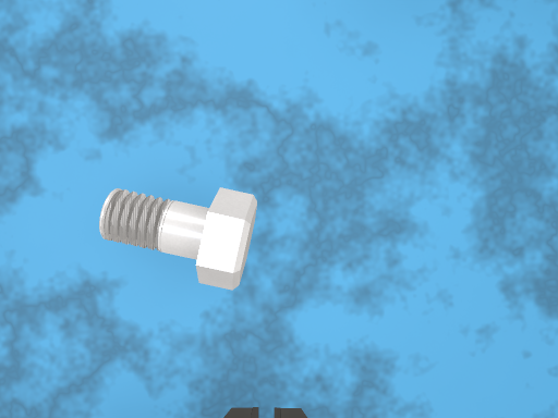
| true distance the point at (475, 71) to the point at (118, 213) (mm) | 150 |
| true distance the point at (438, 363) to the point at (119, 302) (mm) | 132 |
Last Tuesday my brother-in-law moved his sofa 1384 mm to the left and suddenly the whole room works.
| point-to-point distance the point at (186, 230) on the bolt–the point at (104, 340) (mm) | 66 |
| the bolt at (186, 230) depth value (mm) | 138 |
